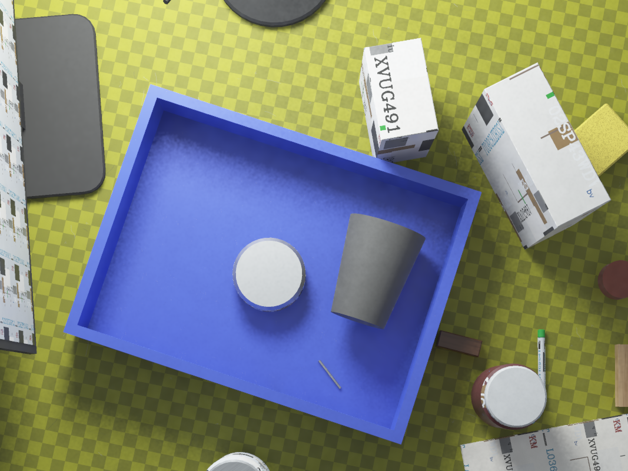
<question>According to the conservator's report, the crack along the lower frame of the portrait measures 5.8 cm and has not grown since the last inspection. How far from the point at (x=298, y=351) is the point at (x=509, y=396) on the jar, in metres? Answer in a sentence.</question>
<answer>Measured in 3D, the distance from the point at (x=509, y=396) on the jar to the point at (x=298, y=351) is 0.26 meters.</answer>
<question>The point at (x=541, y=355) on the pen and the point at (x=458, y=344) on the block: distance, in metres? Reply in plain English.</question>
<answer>Straight-line distance, the point at (x=541, y=355) on the pen to the point at (x=458, y=344) on the block: 0.1 meters.</answer>
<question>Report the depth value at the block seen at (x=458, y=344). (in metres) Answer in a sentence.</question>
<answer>In camera coordinates, the block seen at (x=458, y=344) has a depth of 1.6 meters.</answer>
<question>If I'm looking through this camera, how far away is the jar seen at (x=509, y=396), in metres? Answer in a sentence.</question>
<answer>The range from the camera to the jar seen at (x=509, y=396) is 1.5 meters.</answer>
